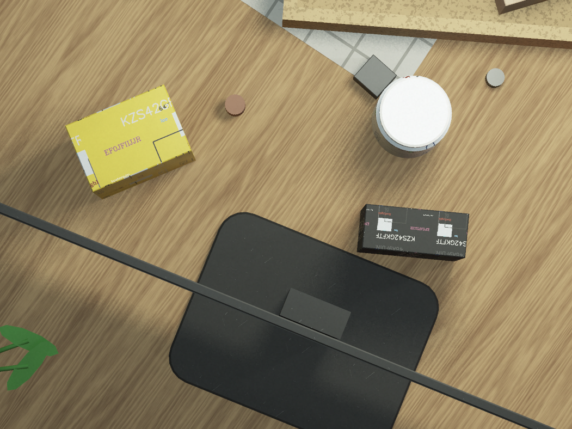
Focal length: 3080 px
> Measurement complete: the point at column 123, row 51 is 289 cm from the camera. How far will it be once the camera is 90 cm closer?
199 cm
